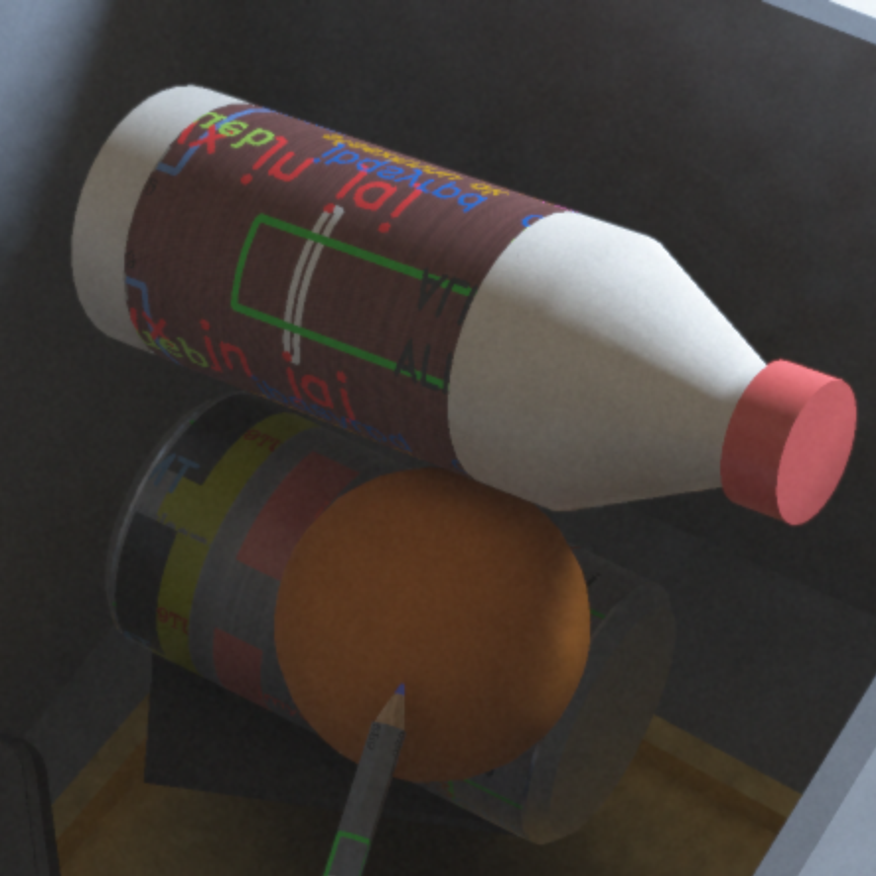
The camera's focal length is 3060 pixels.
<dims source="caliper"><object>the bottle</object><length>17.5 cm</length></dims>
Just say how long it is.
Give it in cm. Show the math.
True size = 17.5 cm (your figure)
So the length is 17.5 cm.
